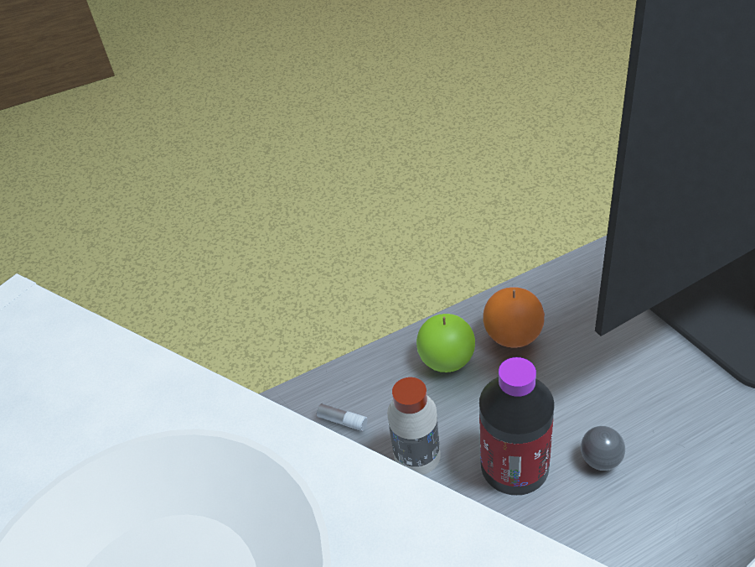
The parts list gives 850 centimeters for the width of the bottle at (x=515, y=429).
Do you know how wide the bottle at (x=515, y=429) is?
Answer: I think there's been a mix-up: it looks like 6.1 centimeters, not 850 centimeters.
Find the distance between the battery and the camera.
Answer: 75.6 centimeters.
